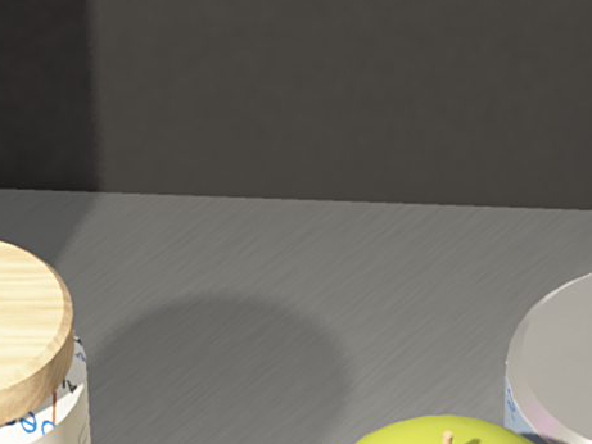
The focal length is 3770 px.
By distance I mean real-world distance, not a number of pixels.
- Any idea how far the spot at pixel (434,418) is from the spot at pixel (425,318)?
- Roughly 12.5 cm in a straight line.
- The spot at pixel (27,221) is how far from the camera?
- That's 112.1 cm.
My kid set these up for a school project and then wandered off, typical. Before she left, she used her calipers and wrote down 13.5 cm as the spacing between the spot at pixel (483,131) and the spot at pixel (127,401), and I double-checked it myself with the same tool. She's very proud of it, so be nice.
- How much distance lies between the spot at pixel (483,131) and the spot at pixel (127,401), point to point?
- 13.5 cm
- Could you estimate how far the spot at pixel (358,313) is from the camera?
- Depth: 109.2 cm.
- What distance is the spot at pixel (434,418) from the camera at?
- The camera is 96.7 cm from the spot at pixel (434,418).
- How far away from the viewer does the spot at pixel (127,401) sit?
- It's 106.6 cm away.
